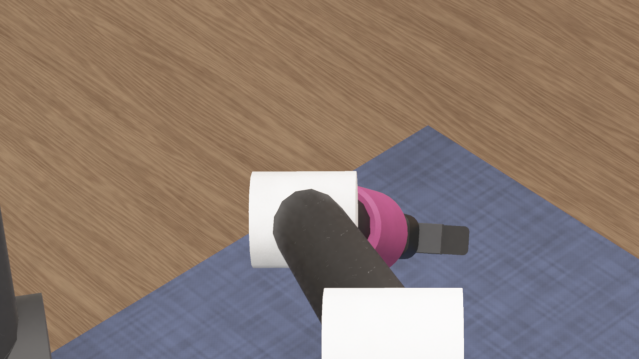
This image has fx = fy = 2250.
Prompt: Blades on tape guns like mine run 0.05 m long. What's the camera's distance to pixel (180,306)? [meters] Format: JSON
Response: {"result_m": 1.72}

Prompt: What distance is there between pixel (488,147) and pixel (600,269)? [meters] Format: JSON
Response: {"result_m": 1.58}

